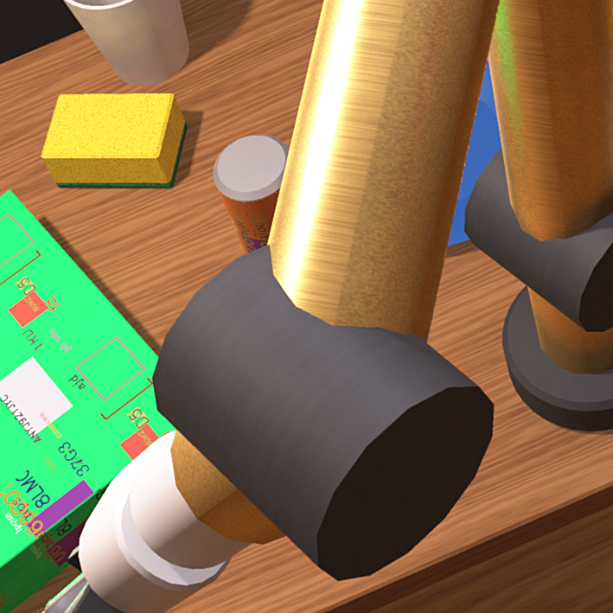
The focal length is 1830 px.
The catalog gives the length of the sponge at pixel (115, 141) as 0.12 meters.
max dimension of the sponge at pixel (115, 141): 0.12 meters
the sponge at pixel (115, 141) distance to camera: 1.58 meters
